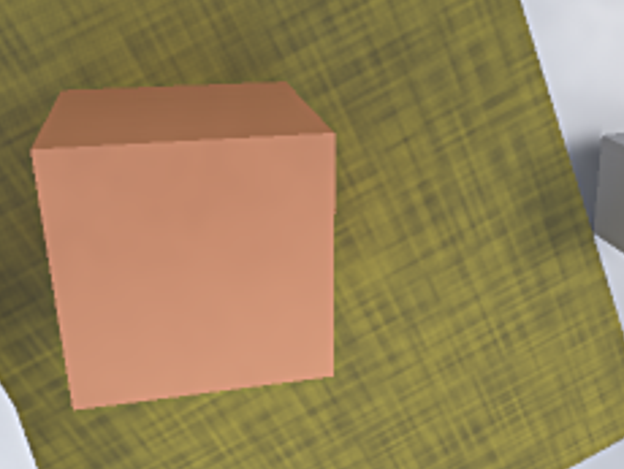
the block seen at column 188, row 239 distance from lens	12.4 cm
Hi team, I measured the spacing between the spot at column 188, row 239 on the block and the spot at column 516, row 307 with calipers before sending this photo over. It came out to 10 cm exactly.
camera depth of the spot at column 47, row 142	10.7 cm
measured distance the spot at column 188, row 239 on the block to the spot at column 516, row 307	10 cm
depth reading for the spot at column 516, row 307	18.3 cm
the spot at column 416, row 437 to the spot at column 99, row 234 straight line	11.3 cm
